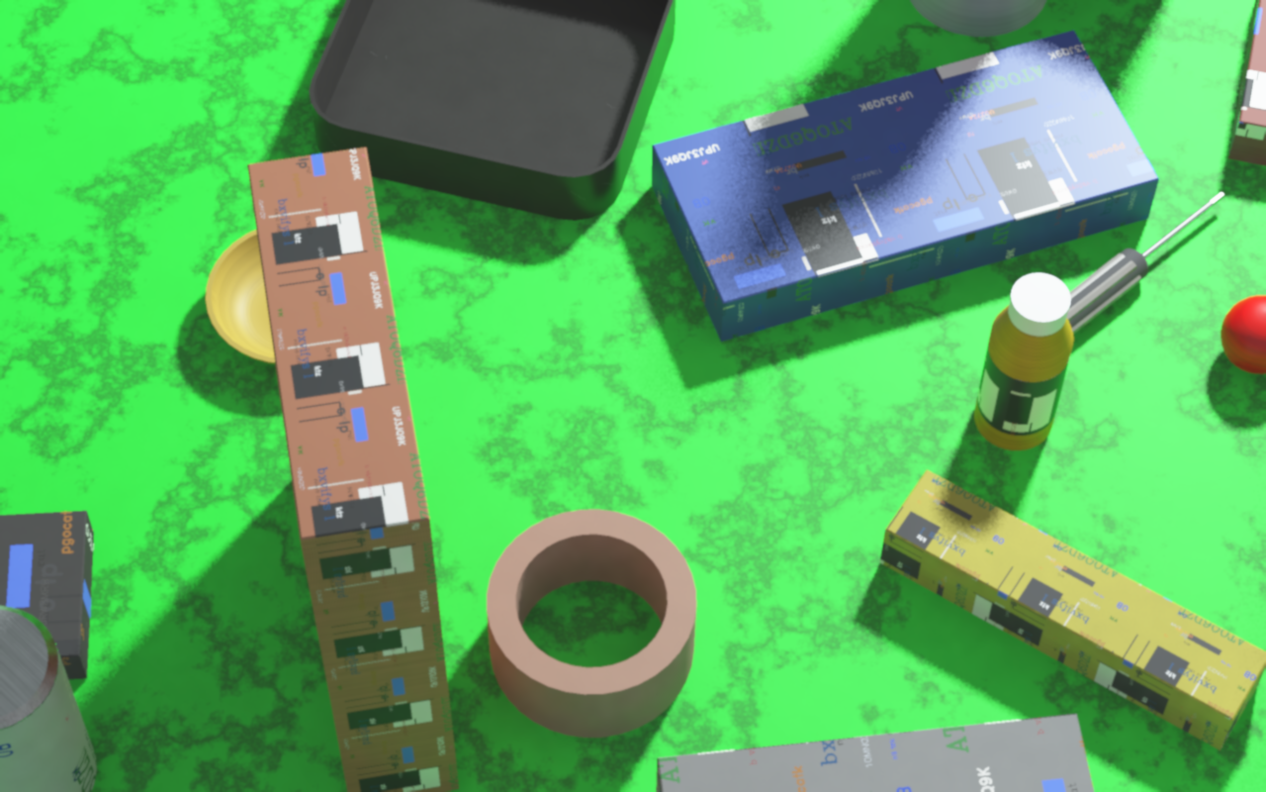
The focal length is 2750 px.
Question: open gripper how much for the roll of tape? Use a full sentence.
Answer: The width across the roll of tape works out to 0.1 meters.

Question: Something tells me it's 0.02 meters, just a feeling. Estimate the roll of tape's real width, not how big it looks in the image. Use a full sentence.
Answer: For the roll of tape, the width is 0.1 meters.

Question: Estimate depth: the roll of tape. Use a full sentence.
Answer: Measured from the camera, the roll of tape is 1.42 meters away.

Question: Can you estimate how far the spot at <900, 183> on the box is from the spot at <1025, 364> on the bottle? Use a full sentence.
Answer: Taking depth into account, the spot at <1025, 364> on the bottle and the spot at <900, 183> on the box are 0.16 meters apart.

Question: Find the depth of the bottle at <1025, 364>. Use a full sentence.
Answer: Seen from the camera, the bottle at <1025, 364> lies at a depth of 1.41 meters.

